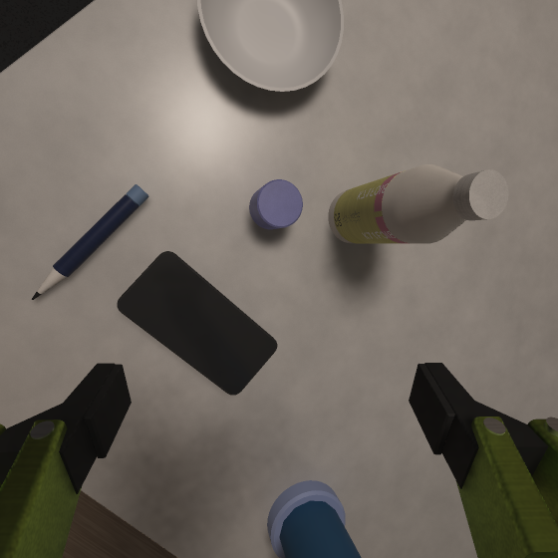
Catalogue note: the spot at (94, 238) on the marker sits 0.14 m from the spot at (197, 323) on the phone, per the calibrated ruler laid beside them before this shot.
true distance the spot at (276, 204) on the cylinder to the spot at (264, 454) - 0.317 m
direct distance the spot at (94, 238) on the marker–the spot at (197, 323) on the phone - 0.14 m
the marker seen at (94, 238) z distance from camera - 0.35 m
